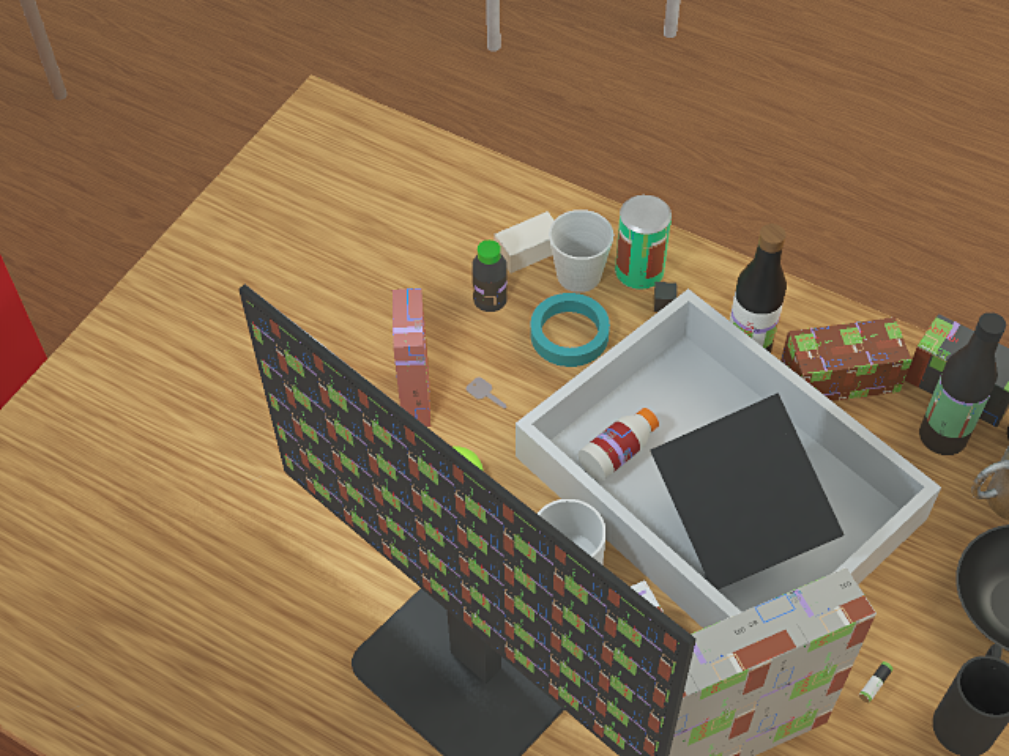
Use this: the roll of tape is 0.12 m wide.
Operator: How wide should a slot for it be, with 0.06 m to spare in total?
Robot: 0.18 m
